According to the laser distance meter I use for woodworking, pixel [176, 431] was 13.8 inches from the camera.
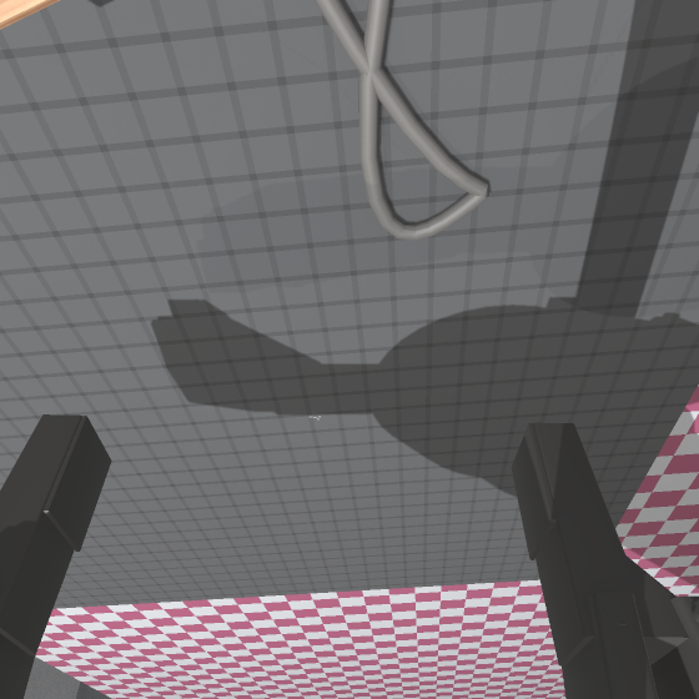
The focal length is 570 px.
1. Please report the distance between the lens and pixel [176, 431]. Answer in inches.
That's 13.8 inches.
